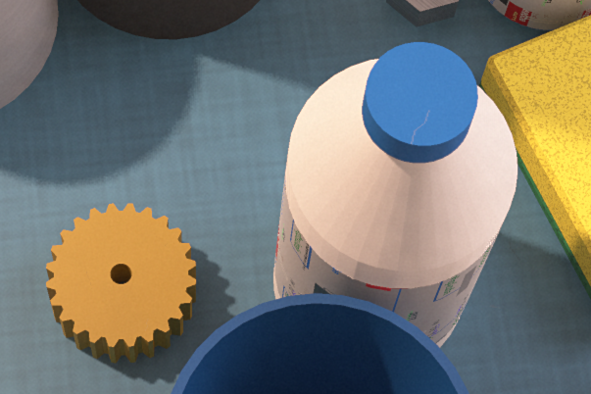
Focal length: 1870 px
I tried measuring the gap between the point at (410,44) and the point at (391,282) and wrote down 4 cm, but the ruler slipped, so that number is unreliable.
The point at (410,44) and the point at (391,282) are 8 cm apart.
